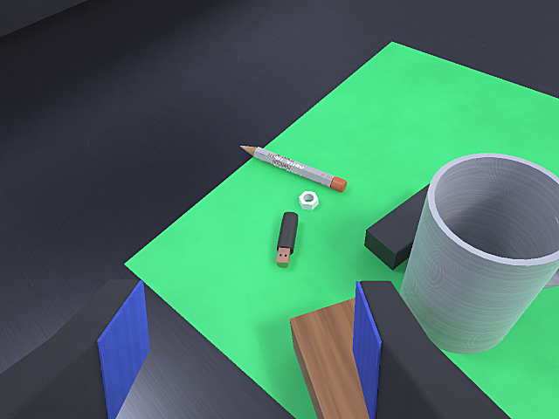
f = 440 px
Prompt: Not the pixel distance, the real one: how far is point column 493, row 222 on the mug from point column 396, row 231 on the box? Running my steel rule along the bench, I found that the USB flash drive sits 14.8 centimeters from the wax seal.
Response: Looks like 5.9 centimeters.

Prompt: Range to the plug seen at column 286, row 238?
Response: It's 30.7 centimeters away.

